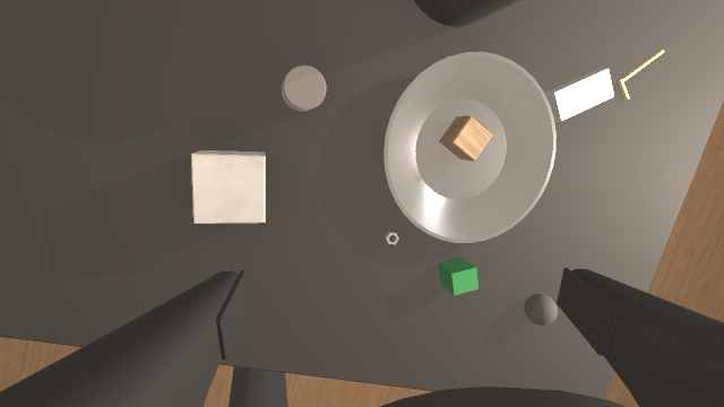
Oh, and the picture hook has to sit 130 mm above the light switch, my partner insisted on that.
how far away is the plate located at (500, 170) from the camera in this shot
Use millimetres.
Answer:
334 mm
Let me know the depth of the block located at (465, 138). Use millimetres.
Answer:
294 mm
